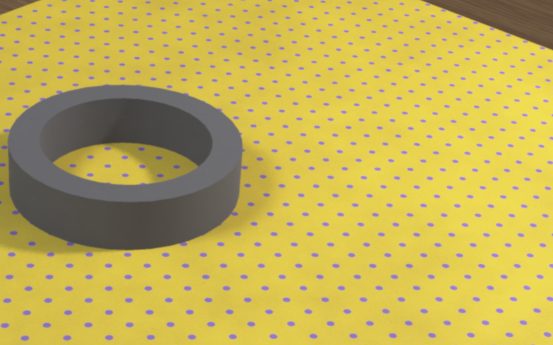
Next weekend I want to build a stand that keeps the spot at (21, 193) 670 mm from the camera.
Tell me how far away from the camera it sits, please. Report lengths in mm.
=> 587
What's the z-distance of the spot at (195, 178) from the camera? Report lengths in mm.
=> 584
